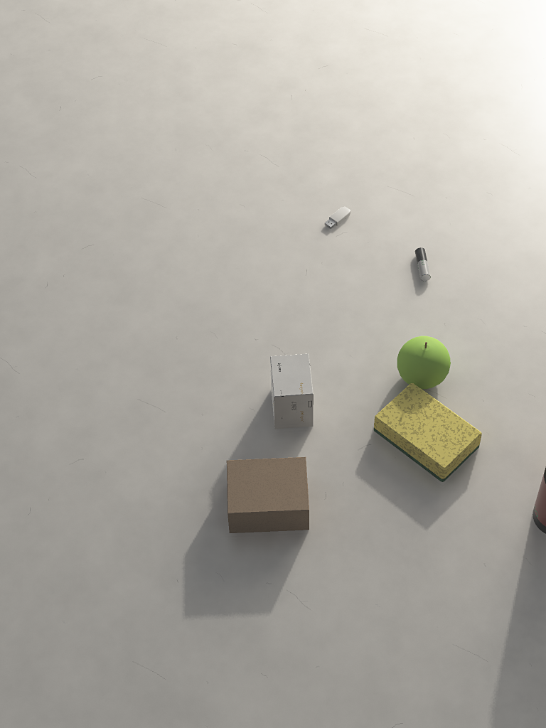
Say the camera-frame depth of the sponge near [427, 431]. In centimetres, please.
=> about 156 cm
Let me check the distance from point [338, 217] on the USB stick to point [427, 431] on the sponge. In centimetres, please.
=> about 40 cm
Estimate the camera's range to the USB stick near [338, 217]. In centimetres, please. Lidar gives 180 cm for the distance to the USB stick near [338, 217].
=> 180 cm
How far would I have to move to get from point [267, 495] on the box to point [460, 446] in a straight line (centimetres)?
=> about 25 cm
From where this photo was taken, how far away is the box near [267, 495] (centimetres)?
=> about 148 cm
